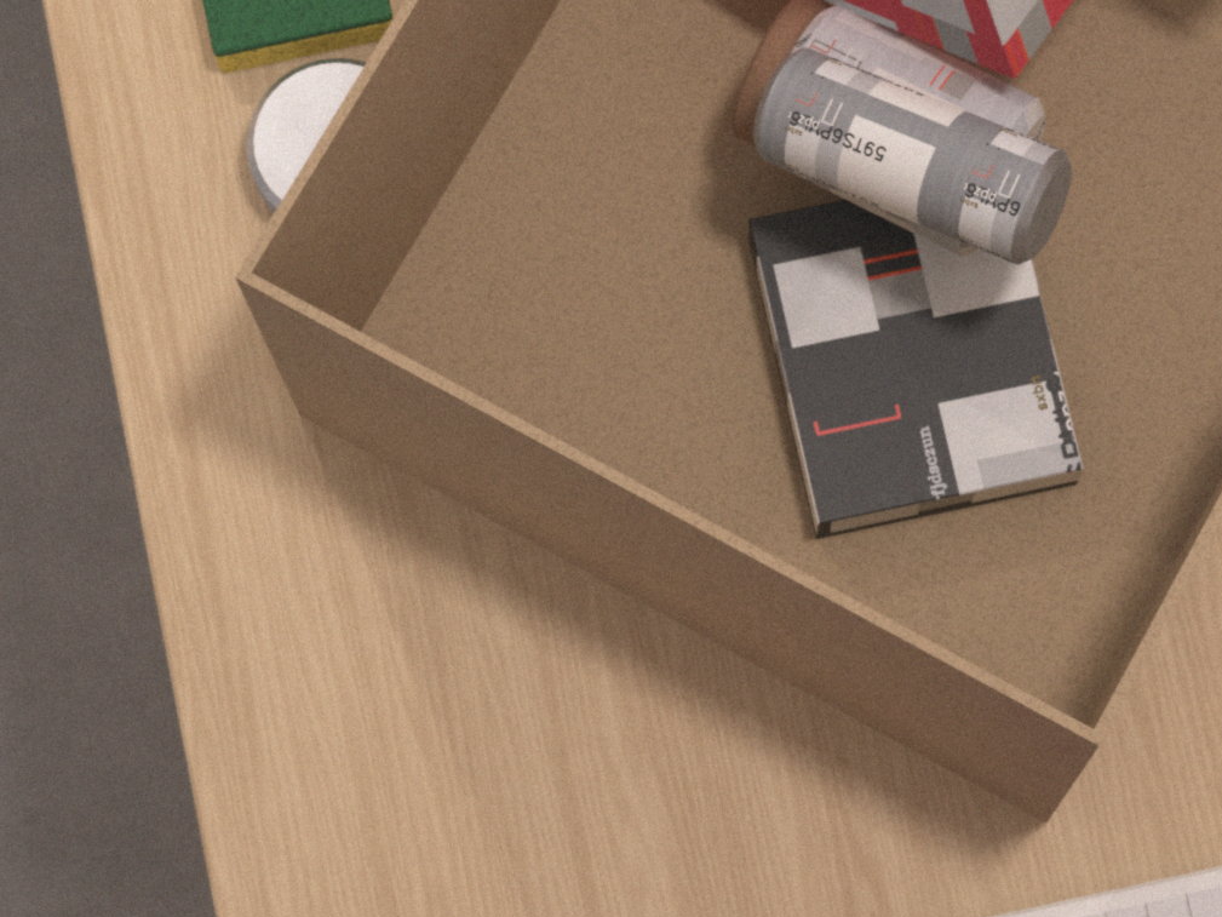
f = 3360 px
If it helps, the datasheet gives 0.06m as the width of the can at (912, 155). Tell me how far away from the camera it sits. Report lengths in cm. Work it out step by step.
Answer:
Real size = 6.0 cm, as given
Opposite edges: (888, 211), (934, 98)
Apparent size = √((934 - 888)² + (211 - 98)²) = 122 px
Depth = focal length × real size / apparent size = 3360 × 6.0 / 122 = 165.2 cm
